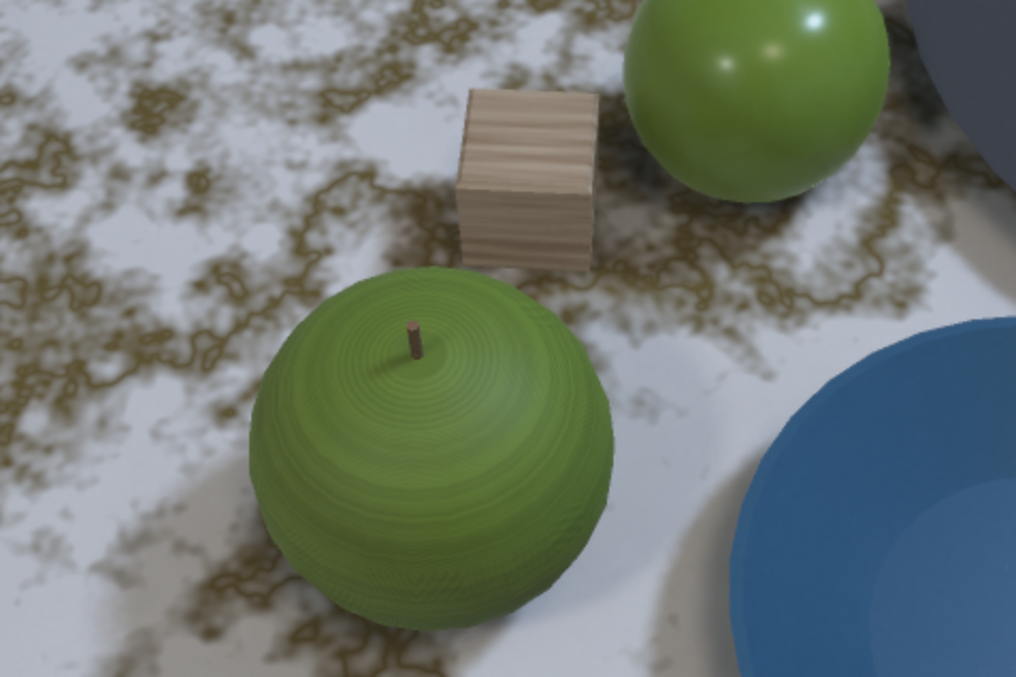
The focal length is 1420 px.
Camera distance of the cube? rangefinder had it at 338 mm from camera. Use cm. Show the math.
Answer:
Distance from the camera = 33.8 cm (your figure)
So the depth is 33.8 cm.
